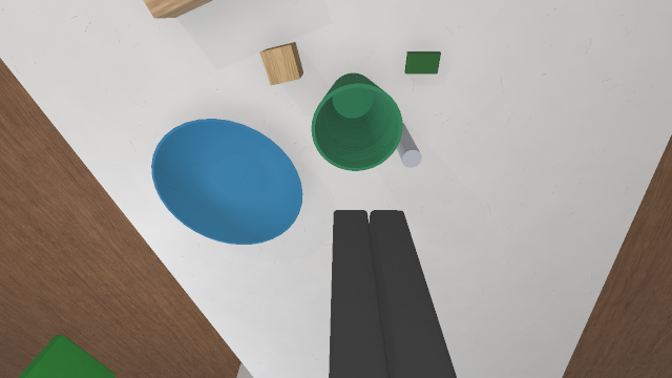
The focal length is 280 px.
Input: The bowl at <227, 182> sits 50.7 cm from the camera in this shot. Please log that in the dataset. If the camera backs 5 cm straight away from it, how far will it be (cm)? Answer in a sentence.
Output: That comes to 55.7 cm.
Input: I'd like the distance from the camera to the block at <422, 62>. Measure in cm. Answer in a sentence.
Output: The range from the camera to the block at <422, 62> is 38.3 cm.
